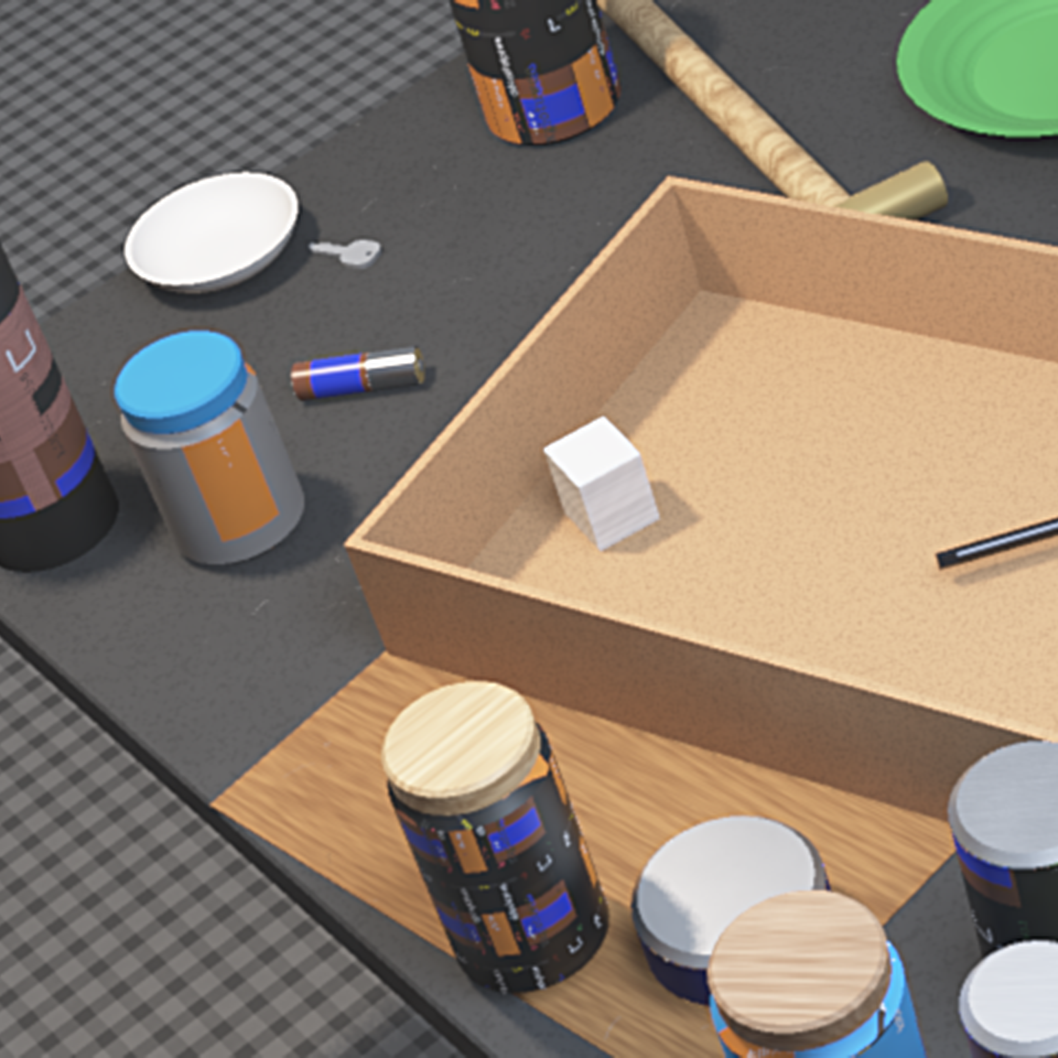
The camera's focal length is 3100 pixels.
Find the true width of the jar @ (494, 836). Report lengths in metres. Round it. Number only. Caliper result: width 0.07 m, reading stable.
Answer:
0.07
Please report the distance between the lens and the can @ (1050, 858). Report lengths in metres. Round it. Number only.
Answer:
1.19
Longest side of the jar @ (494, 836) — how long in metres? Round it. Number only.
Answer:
0.14
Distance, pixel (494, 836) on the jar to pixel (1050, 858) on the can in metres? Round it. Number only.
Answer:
0.24
